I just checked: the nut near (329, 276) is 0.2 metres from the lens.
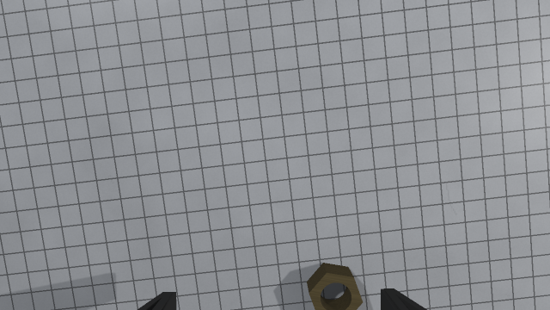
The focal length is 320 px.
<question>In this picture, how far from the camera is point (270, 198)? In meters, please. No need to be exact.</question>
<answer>about 0.21 metres</answer>
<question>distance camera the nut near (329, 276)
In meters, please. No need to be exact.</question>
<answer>0.2 metres</answer>
